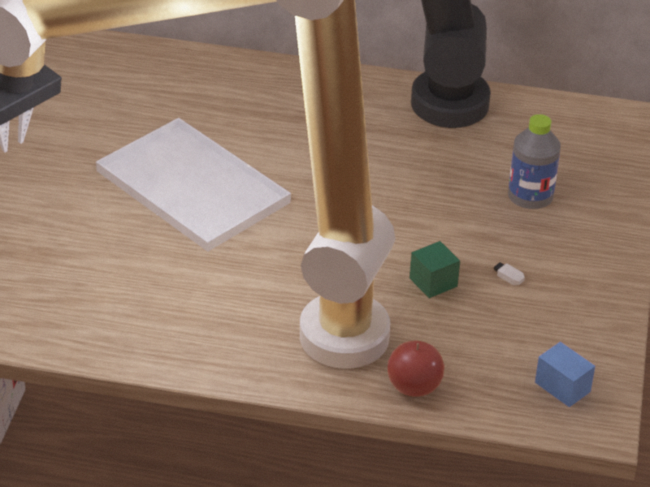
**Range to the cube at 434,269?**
2.31 m

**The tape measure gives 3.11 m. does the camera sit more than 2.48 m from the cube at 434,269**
yep

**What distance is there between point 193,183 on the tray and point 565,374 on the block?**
0.86 m

